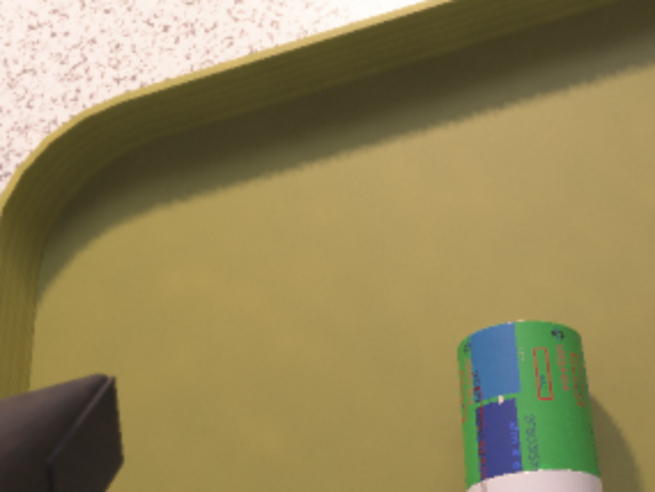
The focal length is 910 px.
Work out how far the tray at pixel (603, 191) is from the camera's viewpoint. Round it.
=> 27 centimetres
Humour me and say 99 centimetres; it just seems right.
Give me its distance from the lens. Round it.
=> 27 centimetres
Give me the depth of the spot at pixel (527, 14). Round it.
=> 30 centimetres
